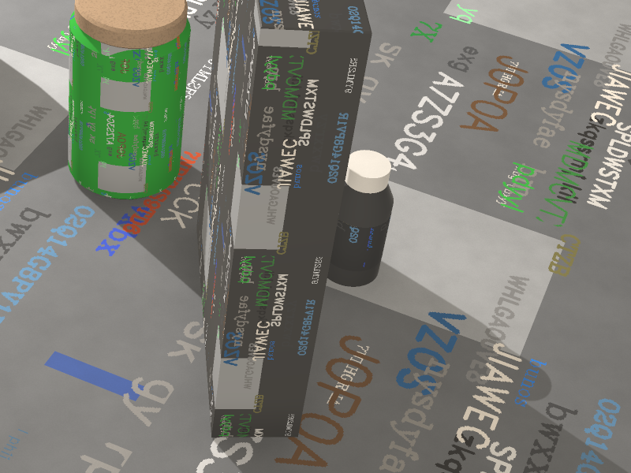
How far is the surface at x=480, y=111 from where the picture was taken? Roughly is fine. Estimated at 113 centimetres.
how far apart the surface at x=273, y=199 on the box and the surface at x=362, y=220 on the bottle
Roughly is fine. roughly 21 centimetres
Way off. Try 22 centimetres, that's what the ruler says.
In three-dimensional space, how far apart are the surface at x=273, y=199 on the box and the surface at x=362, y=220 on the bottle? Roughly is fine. From what you told me, 22 centimetres.
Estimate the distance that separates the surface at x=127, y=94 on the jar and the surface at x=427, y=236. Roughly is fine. Straight line: 26 centimetres.
